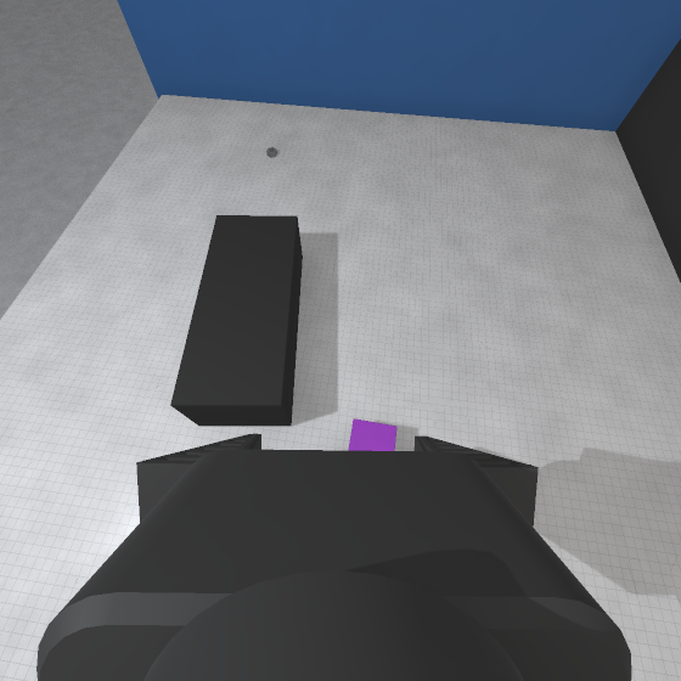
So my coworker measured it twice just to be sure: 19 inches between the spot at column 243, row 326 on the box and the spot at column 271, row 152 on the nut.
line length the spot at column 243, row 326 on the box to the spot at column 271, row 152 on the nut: 19 inches
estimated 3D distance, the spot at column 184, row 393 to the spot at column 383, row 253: 15.6 inches
